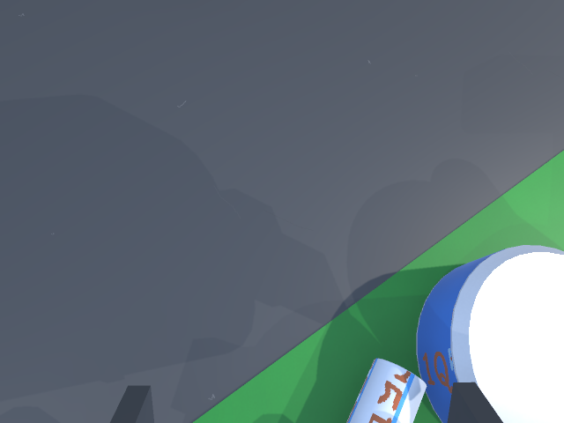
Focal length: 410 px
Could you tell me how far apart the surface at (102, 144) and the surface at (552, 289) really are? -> around 0.194 m
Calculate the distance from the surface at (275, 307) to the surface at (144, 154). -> around 0.089 m
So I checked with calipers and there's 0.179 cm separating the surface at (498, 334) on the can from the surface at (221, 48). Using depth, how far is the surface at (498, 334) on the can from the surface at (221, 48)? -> About 0.179 m, going by the photo. Is 0.179 cm a typo?
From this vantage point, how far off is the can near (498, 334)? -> around 0.145 m
